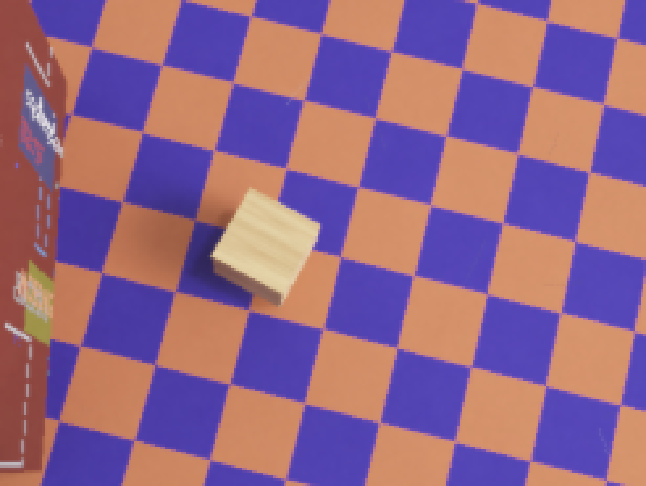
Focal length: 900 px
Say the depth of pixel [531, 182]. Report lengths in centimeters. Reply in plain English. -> Seen from the camera, pixel [531, 182] lies at a depth of 26.4 cm.
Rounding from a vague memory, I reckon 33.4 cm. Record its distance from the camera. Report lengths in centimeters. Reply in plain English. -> Seen from the camera, pixel [531, 182] lies at a depth of 26.4 cm.
